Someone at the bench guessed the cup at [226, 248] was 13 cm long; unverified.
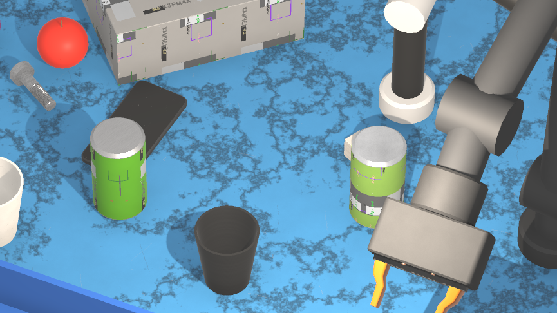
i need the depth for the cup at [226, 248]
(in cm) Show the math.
Physical span ≈ 10.8 cm
Edges: (226, 205), (226, 295)
Span in pixels = 295 - 205 = 90 px
Focal length ≈ 3530 px
Distance from the camera = focal length * physical span / span in pixels = 3530 * 10.8 / 90 = 423.6 cm
